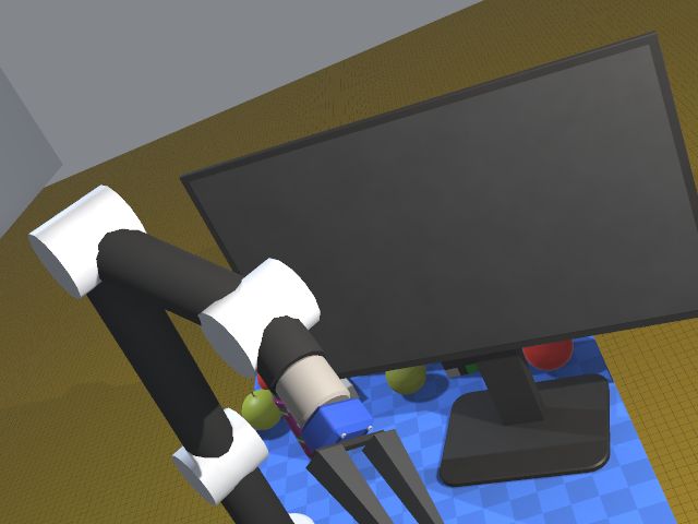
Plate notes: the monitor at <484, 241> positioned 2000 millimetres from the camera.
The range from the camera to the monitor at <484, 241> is 2000 millimetres.
